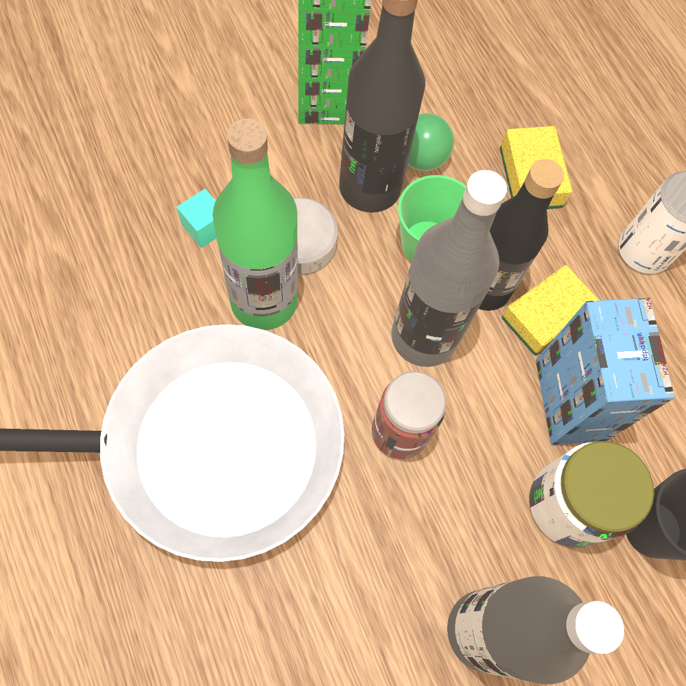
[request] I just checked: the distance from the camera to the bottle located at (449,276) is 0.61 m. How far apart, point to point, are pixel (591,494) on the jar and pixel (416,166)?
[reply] 0.404 m
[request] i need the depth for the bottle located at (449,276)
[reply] 0.61 m
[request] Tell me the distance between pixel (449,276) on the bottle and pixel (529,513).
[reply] 0.271 m
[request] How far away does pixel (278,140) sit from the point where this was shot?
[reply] 0.877 m
